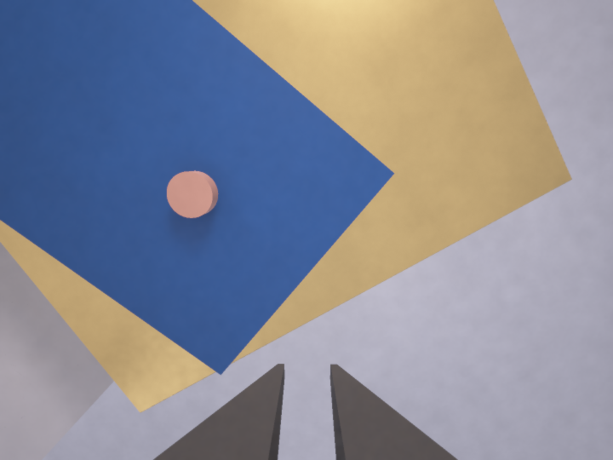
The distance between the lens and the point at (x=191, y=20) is 34.4 cm.
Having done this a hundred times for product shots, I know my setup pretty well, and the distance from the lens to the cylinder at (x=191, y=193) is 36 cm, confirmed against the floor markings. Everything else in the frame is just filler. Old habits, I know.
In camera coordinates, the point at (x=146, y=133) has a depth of 36.8 cm.
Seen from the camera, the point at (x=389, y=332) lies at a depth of 120.4 cm.
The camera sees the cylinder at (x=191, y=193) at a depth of 36 cm.
